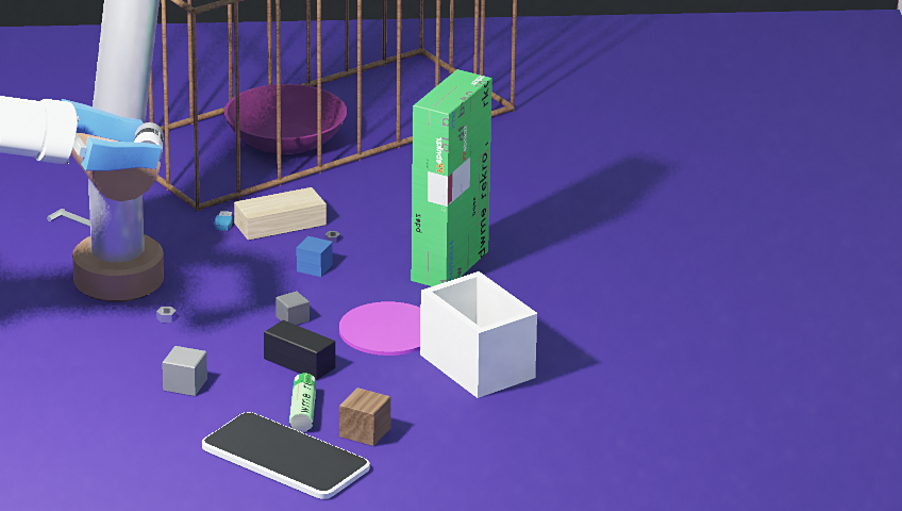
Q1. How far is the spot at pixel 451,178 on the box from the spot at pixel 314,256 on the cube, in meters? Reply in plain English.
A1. My estimate is 0.16 meters.

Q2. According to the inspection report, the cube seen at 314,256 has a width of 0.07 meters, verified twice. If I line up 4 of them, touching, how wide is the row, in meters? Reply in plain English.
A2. It works out to 0.28 meters.

